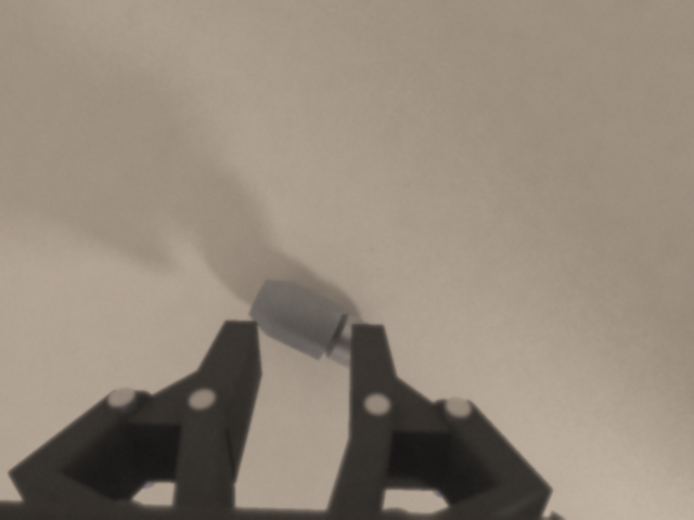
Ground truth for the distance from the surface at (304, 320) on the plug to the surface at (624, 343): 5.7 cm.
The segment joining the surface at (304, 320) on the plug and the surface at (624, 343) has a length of 5.7 cm.
